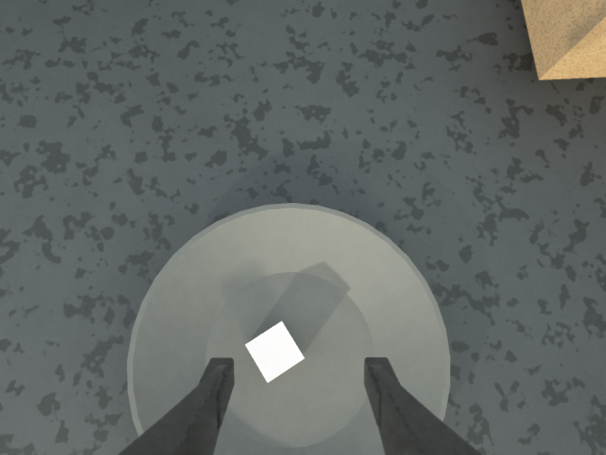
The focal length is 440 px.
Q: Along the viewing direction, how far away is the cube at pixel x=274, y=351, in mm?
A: 235 mm
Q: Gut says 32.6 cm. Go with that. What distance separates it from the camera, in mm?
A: 235 mm
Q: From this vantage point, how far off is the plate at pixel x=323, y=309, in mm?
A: 264 mm
